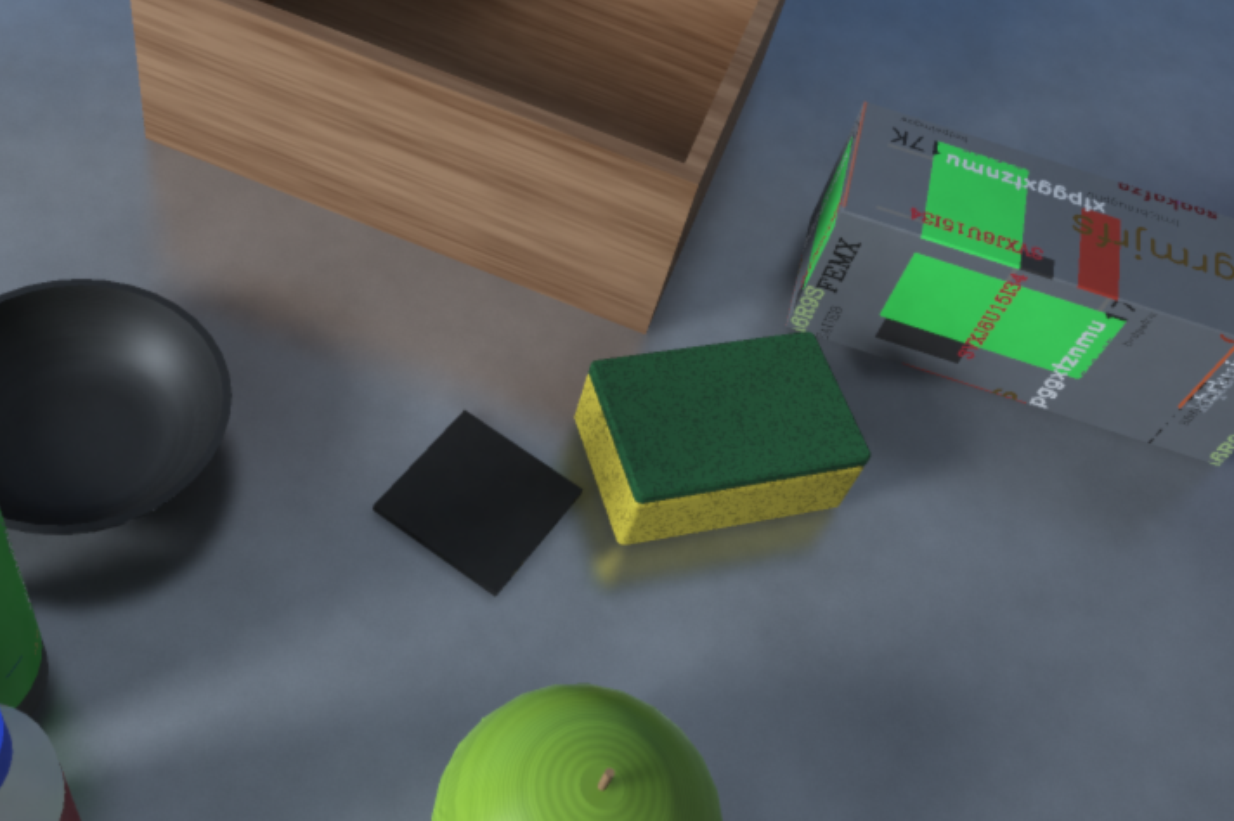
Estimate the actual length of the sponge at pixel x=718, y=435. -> about 0.096 m
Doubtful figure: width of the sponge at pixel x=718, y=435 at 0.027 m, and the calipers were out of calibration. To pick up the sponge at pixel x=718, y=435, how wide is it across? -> about 0.065 m
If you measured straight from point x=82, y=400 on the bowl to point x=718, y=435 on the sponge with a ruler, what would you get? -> about 0.224 m
